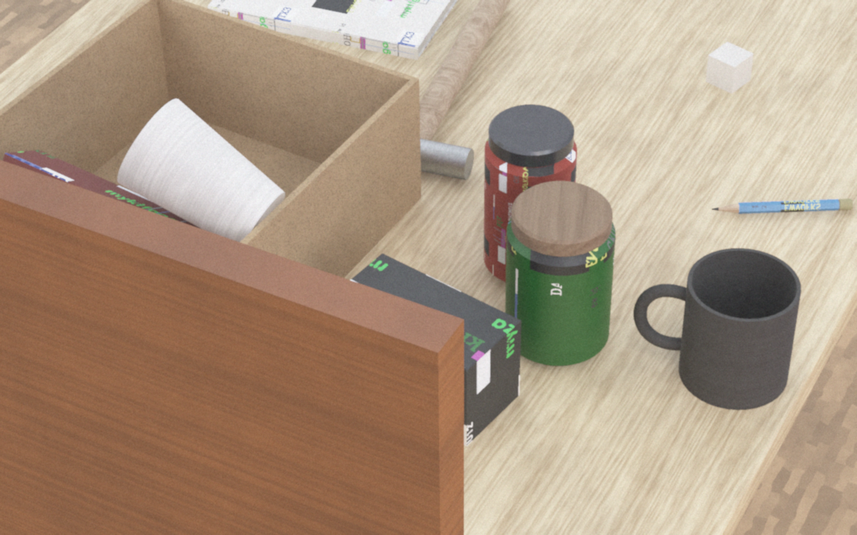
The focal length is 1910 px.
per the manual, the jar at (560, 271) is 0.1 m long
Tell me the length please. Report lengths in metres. 0.1 m.
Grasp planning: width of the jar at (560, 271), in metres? ~0.06 m.
